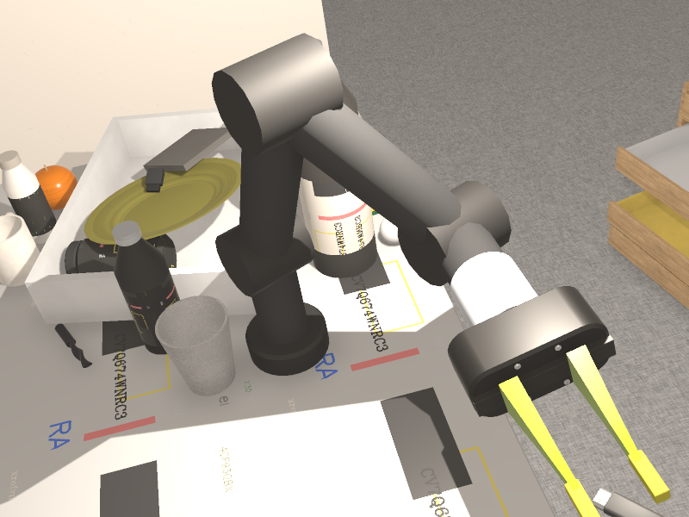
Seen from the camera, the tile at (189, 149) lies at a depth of 1.21m.
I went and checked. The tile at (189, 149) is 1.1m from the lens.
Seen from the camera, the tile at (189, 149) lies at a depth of 1.1m.
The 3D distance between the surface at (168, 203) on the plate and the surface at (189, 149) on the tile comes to 0.11m.
